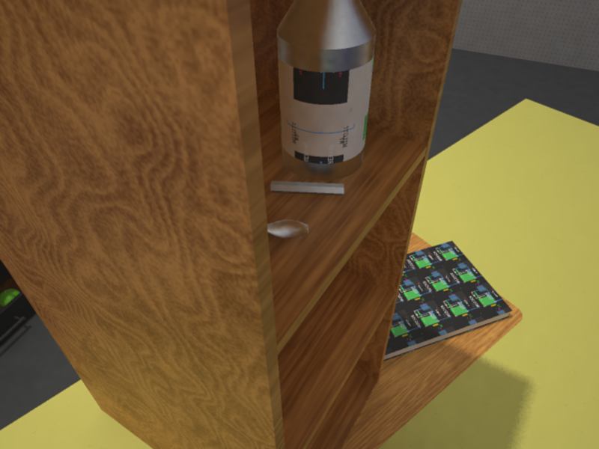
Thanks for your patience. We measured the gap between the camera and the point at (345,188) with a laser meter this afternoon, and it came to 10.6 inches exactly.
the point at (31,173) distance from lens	8 inches
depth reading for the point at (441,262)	24.9 inches
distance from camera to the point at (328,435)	18.4 inches
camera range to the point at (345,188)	10.6 inches
